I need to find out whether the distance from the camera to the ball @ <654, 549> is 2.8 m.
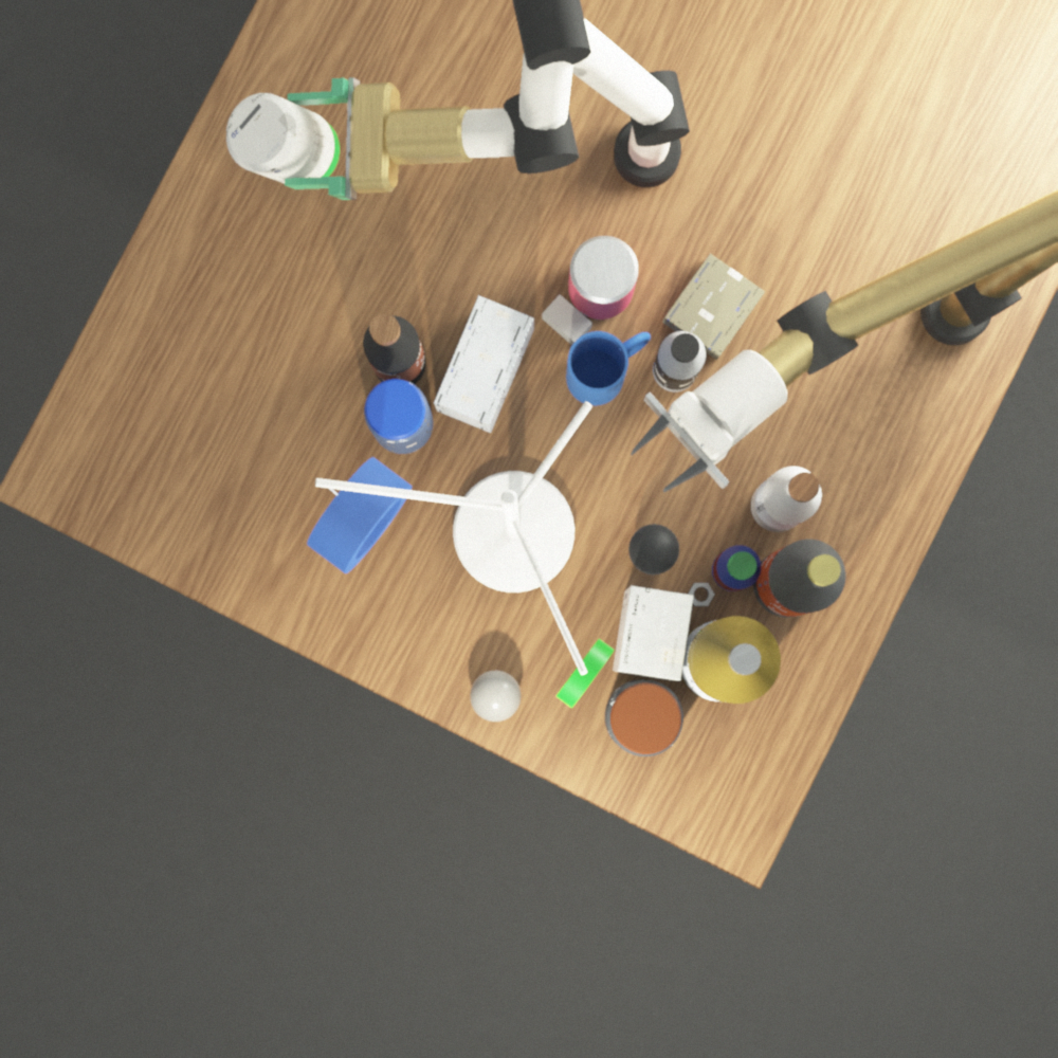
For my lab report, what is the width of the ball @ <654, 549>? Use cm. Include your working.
Depth: about 221.5 cm
Edges: (628, 549), (678, 549)
Apparent size = 678 - 628 = 50 px
Focal length: about 2010 px
Physical size = depth * apparent size / focal length = 221.5 * 50 / 2010 = 5.5 cm
